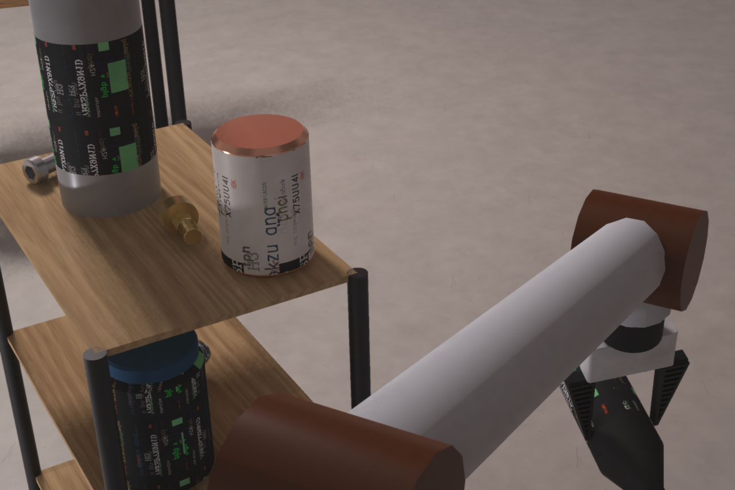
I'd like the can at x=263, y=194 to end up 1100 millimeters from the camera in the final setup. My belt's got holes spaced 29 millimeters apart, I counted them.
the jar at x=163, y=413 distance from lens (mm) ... 905
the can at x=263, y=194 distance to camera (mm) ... 860
